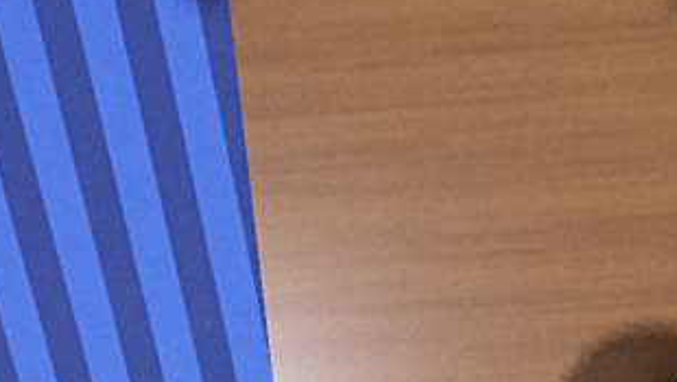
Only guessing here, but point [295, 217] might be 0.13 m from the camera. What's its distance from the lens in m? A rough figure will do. 0.22 m
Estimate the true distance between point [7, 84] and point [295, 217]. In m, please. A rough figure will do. 0.07 m
